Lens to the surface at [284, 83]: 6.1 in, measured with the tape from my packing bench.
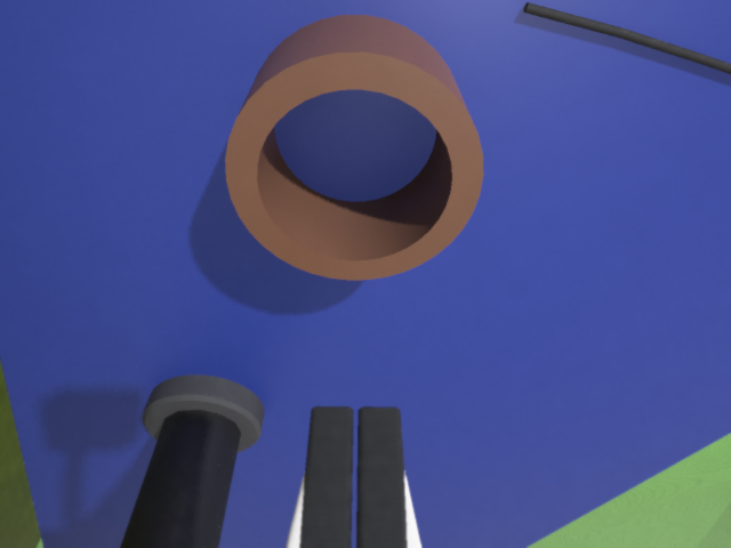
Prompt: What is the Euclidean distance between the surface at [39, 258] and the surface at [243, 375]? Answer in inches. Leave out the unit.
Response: 6

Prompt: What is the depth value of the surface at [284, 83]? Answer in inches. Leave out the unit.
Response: 6.1

